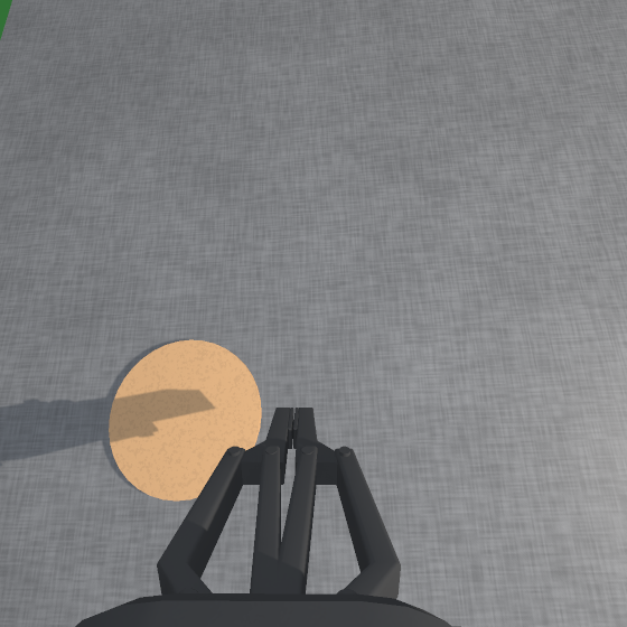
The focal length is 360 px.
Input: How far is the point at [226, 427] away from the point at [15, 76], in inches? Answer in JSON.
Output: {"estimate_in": 14.6}
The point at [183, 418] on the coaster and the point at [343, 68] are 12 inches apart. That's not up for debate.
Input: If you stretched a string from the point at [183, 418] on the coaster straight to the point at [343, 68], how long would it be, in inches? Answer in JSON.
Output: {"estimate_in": 12}
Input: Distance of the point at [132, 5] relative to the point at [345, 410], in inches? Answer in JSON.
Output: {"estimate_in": 16.8}
